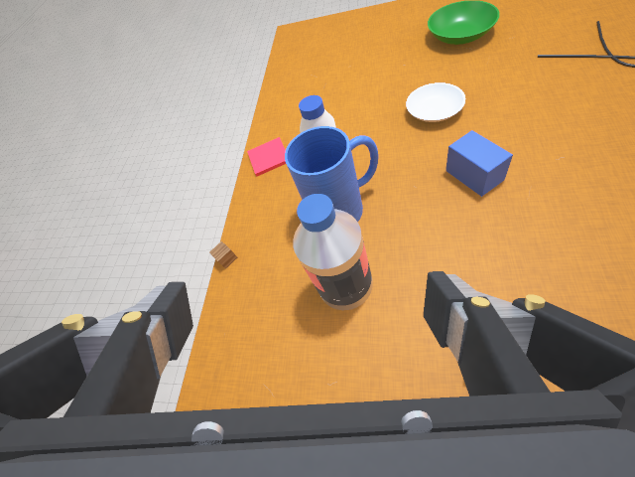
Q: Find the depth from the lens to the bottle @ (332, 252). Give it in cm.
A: 29
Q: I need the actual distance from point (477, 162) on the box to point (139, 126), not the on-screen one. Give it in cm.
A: 194.5
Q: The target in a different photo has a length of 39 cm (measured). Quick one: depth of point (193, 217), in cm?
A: 139.6
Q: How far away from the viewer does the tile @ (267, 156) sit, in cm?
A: 54
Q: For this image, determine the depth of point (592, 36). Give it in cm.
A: 51.9
